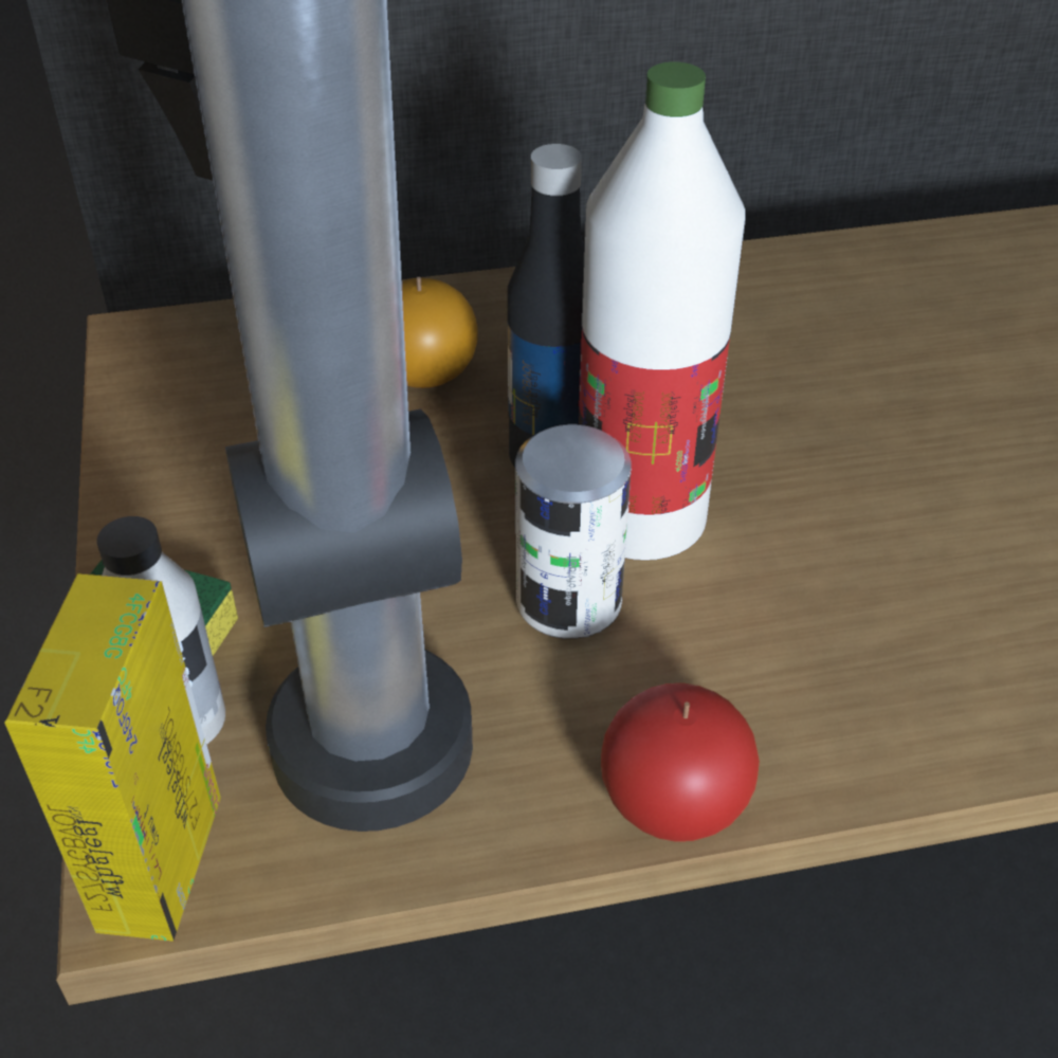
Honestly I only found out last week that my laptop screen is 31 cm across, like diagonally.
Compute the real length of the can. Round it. That's around 13 cm.
